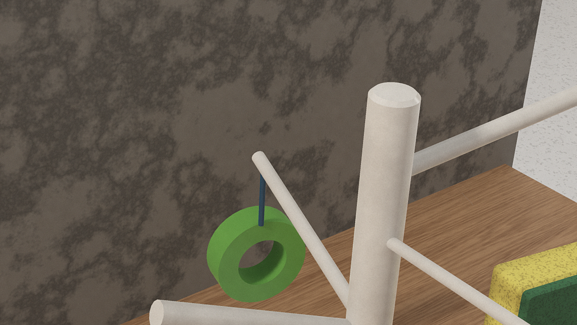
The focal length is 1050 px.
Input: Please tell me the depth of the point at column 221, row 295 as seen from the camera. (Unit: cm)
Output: The distance between the lens and the point at column 221, row 295 is 78.4 centimetres.
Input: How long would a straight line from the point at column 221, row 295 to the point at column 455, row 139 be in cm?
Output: A straight line from the point at column 221, row 295 to the point at column 455, row 139 would be 34.4 centimetres long.
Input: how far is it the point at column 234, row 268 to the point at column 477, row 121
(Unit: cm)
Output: The 3D distance between the point at column 234, row 268 and the point at column 477, row 121 comes to 37.2 centimetres.
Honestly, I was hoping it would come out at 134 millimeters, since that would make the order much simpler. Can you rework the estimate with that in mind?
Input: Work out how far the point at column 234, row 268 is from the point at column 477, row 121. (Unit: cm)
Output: Measured point to point, the point at column 234, row 268 and the point at column 477, row 121 are 37.2 centimetres apart.
